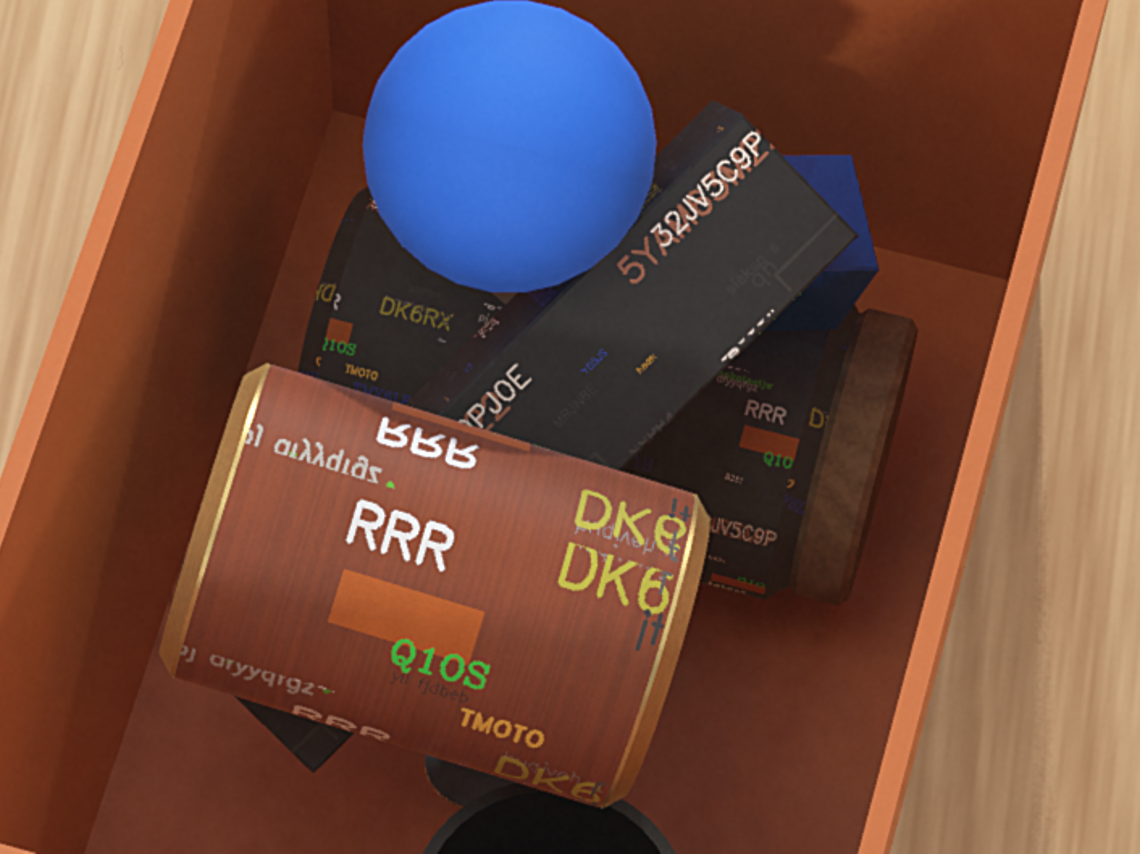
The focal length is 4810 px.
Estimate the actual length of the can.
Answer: 11 cm
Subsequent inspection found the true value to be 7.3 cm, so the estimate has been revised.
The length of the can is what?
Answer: 7.3 cm
